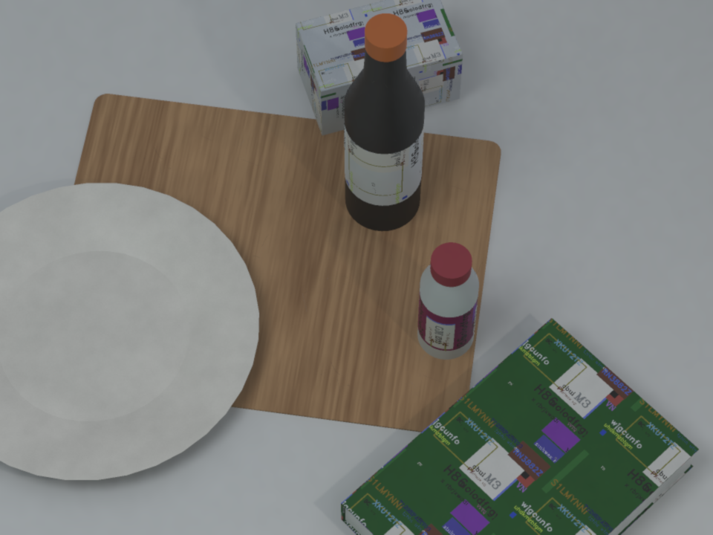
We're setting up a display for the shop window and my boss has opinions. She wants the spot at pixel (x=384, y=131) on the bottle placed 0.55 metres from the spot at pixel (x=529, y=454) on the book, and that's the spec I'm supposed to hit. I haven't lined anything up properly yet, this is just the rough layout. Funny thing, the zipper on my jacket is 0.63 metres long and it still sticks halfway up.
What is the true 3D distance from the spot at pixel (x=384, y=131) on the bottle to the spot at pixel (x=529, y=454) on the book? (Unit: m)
Roughly 0.26 metres.
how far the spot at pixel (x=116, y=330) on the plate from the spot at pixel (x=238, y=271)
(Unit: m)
Roughly 0.1 metres.
